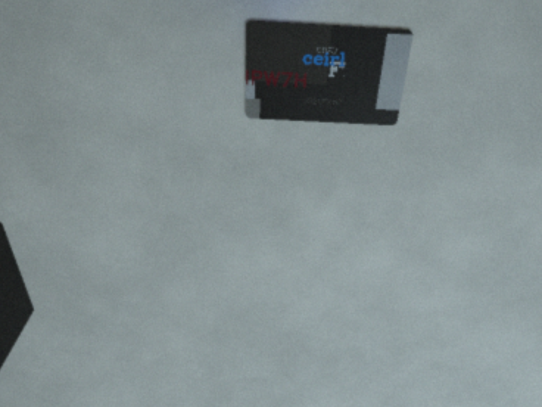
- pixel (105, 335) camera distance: 41.4 cm
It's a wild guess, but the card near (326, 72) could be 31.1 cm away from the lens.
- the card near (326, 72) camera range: 29.1 cm
